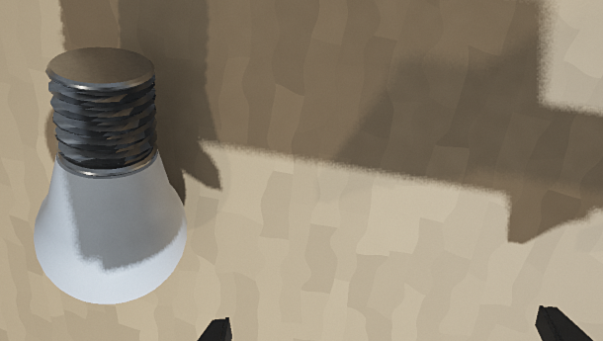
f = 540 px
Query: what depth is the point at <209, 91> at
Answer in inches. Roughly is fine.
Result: Roughly 6 inches
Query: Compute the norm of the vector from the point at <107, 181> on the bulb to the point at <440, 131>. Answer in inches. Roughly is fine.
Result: Roughly 3 inches
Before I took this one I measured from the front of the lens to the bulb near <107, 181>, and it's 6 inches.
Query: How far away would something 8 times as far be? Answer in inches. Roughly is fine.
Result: 48 inches
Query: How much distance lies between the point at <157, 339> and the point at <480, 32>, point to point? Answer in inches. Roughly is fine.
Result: Roughly 7 inches
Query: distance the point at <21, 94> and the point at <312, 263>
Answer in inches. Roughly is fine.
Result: Roughly 5 inches
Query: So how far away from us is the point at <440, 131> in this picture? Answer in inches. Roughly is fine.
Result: Roughly 6 inches
